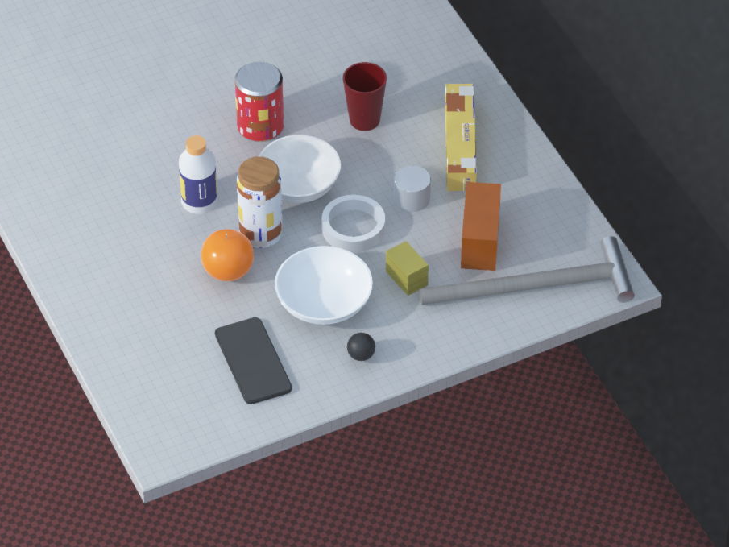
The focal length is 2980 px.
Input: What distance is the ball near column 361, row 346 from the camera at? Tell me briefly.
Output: 4.34 metres.
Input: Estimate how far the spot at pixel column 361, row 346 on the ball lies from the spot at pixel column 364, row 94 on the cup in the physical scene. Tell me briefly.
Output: 0.46 metres or so.
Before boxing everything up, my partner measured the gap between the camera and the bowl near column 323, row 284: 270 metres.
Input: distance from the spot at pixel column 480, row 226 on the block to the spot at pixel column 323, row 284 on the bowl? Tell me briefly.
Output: About 0.25 metres, straight-line.
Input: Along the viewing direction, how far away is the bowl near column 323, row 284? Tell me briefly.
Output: 270 metres can't be right. It looks like about 4.46 metres.
